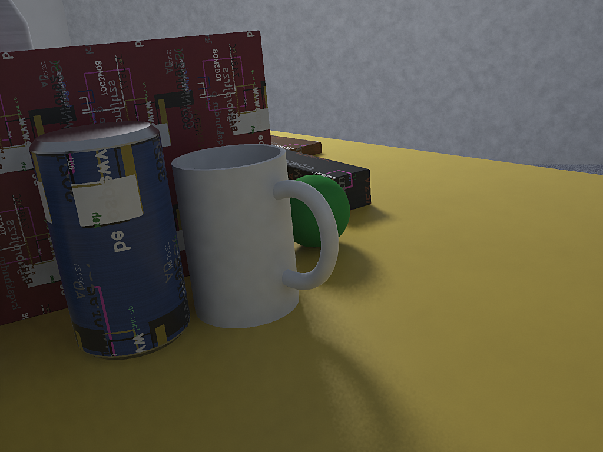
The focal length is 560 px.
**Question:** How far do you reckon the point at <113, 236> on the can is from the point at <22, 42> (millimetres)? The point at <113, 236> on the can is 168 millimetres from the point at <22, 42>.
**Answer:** 168

